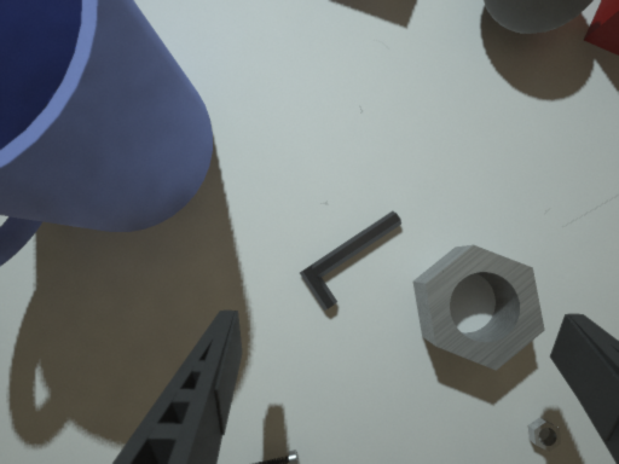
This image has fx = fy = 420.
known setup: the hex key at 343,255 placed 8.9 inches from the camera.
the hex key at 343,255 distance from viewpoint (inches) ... 8.9
